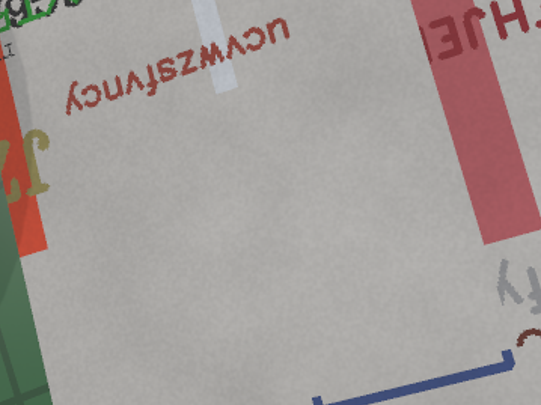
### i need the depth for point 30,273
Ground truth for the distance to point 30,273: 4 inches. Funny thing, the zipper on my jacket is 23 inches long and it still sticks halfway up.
4 inches

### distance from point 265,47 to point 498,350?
Approx. 1.7 inches

